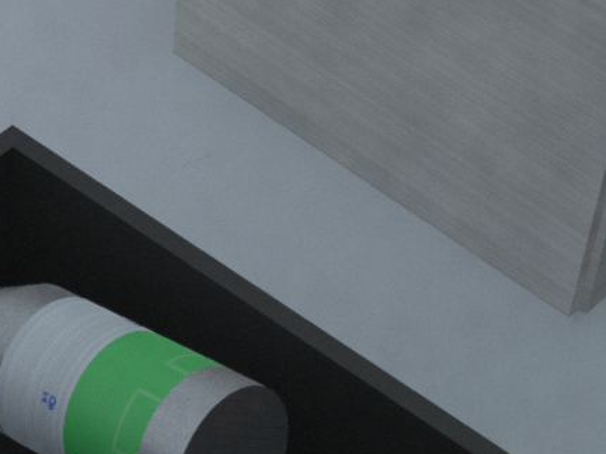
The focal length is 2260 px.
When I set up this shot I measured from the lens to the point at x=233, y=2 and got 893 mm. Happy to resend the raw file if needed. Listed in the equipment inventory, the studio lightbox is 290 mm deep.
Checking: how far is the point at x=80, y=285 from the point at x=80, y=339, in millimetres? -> The point at x=80, y=285 and the point at x=80, y=339 are 97 mm apart.
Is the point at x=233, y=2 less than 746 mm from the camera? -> no
